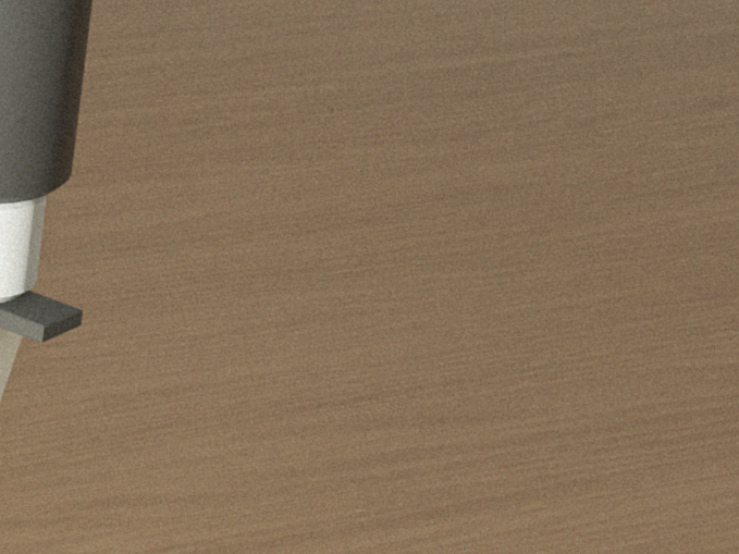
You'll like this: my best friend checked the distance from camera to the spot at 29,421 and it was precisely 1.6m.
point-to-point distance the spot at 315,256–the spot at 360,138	0.2m
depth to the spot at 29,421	1.6m
